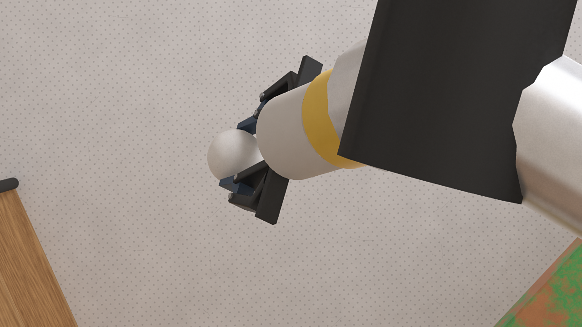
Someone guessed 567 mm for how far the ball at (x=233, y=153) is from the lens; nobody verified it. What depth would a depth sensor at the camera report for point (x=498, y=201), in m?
1.752 m.
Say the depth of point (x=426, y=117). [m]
0.581 m.
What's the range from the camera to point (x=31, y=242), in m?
1.741 m.
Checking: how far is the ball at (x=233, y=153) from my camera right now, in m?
0.823 m.
